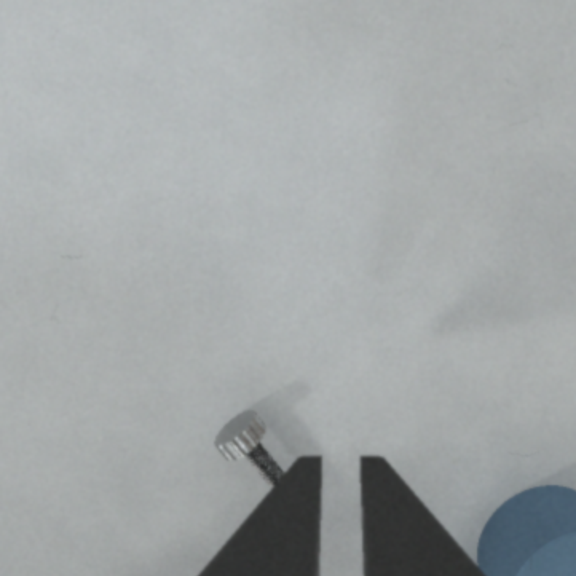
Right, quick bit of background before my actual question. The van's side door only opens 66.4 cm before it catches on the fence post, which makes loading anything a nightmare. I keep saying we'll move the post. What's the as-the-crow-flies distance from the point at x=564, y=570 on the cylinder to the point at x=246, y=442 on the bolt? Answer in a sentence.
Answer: I'd say 8.4 cm.
